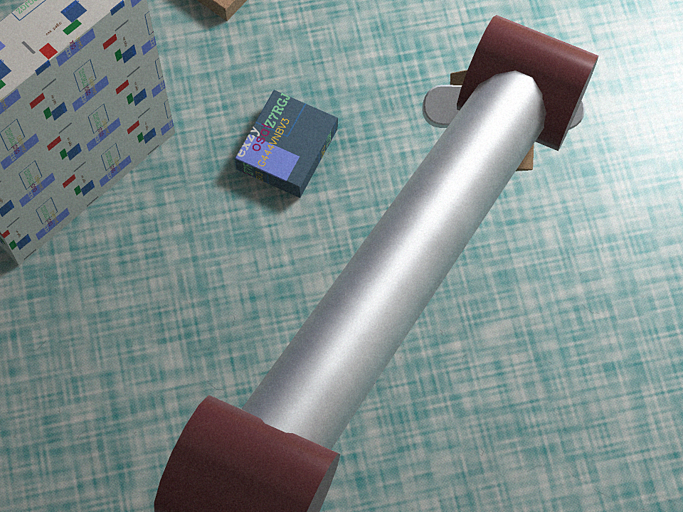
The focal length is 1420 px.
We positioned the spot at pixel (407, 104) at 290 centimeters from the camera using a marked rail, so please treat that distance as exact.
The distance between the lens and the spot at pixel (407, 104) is 290 centimeters.
